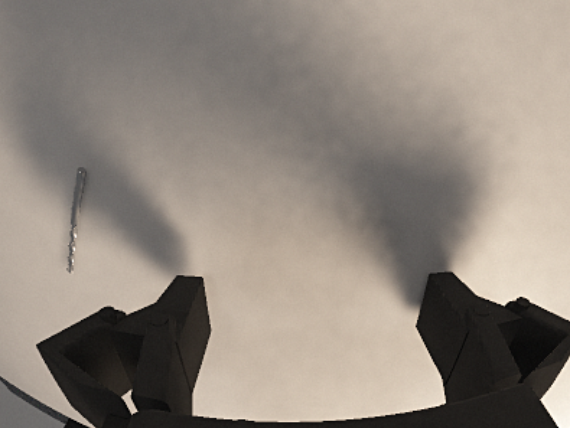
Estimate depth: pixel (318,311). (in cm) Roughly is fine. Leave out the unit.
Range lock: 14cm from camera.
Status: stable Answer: 14
